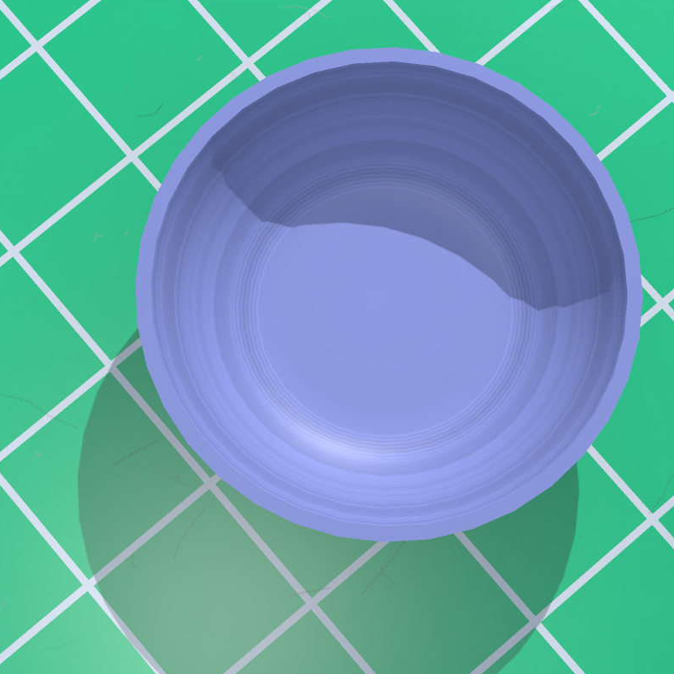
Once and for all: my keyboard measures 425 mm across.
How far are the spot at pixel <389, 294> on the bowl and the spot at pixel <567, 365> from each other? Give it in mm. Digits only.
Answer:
40
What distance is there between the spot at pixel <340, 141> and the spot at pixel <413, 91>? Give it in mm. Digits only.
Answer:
19
